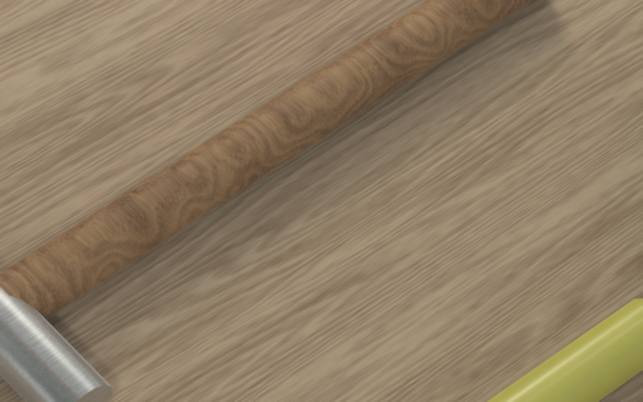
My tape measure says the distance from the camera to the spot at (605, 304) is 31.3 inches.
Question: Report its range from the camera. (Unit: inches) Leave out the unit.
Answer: 31.3

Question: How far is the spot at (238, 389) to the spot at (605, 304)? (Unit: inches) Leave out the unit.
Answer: 4.6

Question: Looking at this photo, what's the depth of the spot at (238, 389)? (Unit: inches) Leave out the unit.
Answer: 29.9

